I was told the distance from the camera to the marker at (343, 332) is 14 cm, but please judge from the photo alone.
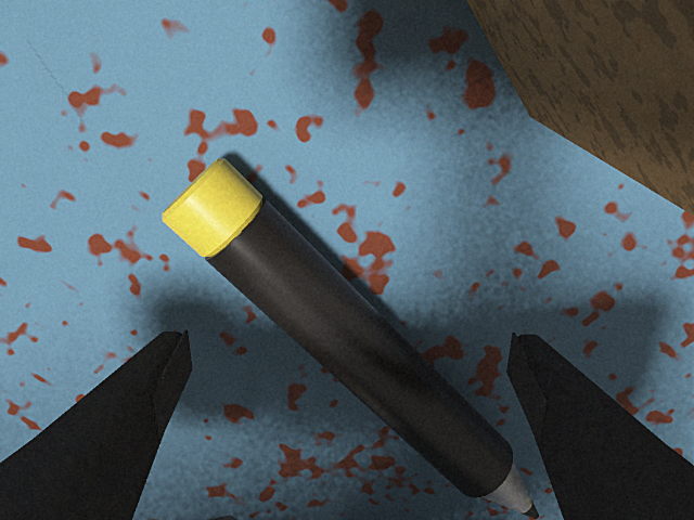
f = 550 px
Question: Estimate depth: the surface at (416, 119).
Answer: roughly 11.8 cm

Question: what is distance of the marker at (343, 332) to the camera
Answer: roughly 11.9 cm

